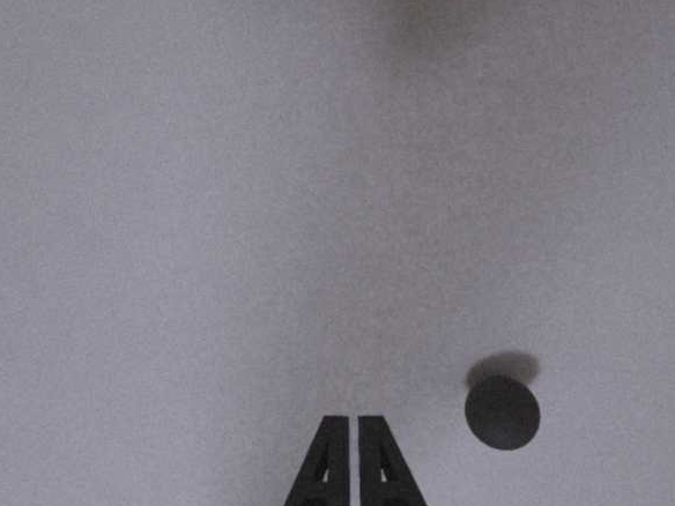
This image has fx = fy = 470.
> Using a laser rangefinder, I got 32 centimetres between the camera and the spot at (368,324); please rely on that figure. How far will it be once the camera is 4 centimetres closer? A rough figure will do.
28 centimetres
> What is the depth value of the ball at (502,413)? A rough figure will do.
~32 centimetres
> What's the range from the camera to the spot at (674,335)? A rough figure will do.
~33 centimetres
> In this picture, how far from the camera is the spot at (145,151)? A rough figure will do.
~24 centimetres
